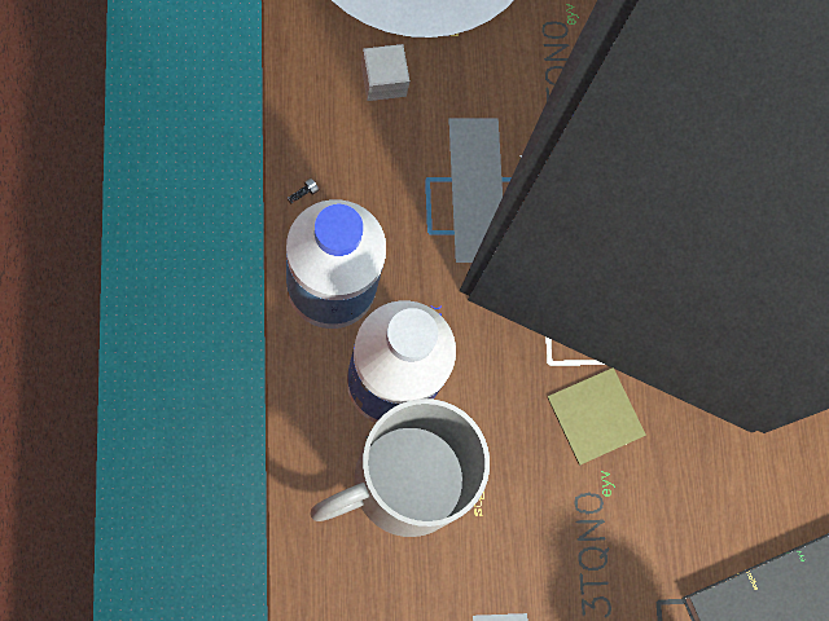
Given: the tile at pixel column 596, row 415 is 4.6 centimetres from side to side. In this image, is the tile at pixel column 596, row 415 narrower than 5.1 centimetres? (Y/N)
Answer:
Y.
